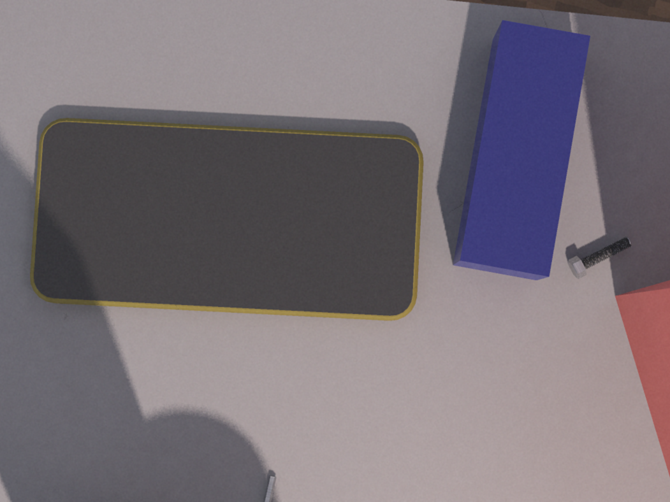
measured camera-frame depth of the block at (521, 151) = 48.2 centimetres
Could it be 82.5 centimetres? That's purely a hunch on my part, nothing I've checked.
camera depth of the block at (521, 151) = 48.2 centimetres
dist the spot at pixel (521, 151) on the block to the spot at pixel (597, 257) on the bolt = 6 centimetres
